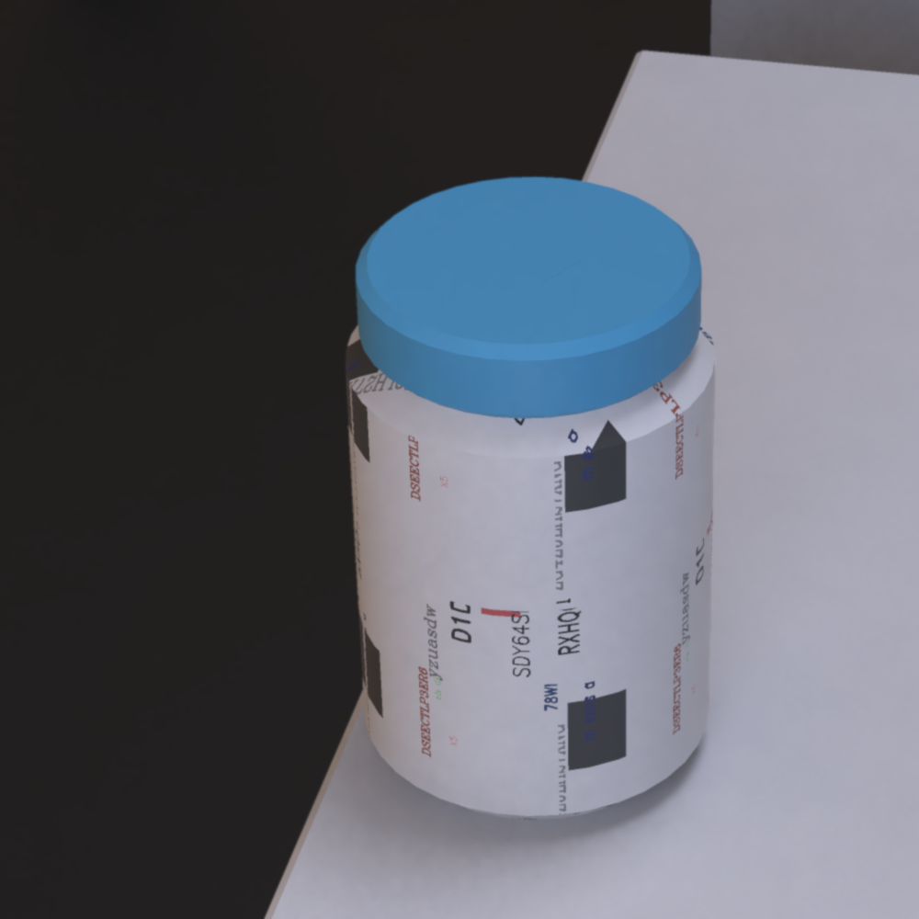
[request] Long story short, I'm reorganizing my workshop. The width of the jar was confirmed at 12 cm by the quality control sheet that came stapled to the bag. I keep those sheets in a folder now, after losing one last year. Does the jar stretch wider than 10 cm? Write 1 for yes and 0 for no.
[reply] 1
